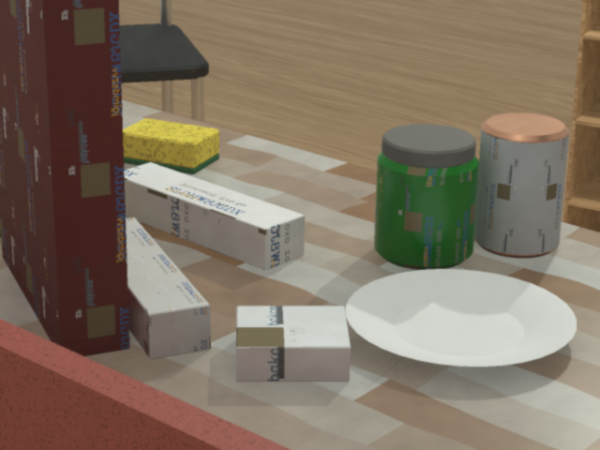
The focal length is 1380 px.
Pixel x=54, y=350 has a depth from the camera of 683 millimetres.
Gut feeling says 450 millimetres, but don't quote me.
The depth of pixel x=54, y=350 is 683 millimetres.
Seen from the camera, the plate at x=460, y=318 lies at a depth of 1060 millimetres.
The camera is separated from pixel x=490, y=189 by 1173 millimetres.
